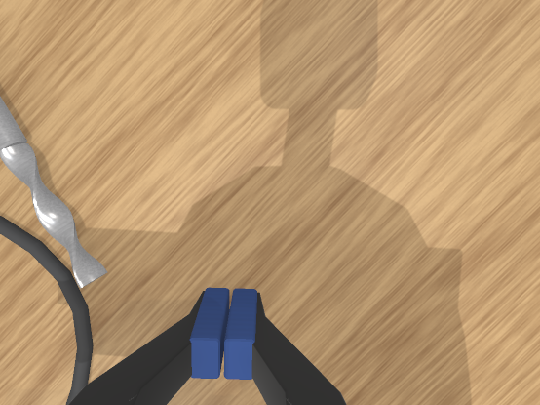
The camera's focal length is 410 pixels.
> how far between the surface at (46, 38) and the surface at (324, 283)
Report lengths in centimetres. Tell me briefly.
I'd say 13.7 centimetres.
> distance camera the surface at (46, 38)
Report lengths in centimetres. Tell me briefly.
Maybe 15.3 centimetres.
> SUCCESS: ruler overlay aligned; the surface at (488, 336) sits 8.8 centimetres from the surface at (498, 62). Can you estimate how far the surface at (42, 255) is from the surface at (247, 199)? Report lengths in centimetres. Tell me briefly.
7.1 centimetres
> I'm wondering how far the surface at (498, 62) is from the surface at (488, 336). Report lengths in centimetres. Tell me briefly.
It comes to 8.8 centimetres.
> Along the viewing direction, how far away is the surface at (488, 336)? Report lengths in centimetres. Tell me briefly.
Depth: 13.5 centimetres.
